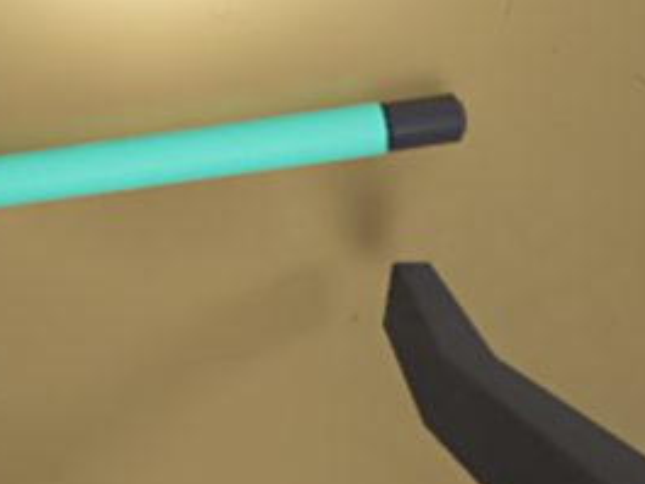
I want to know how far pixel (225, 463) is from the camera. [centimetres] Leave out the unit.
15.7

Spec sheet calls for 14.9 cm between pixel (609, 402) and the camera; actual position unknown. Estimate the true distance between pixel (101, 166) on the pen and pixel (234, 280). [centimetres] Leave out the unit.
3.4

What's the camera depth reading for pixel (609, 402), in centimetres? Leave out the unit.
16.3

